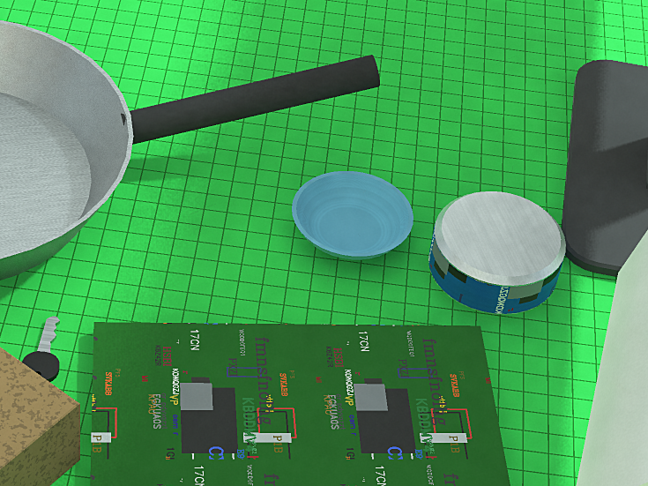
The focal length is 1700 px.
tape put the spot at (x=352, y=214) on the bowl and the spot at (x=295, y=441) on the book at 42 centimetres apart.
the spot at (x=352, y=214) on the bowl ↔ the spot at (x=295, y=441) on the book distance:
42 centimetres
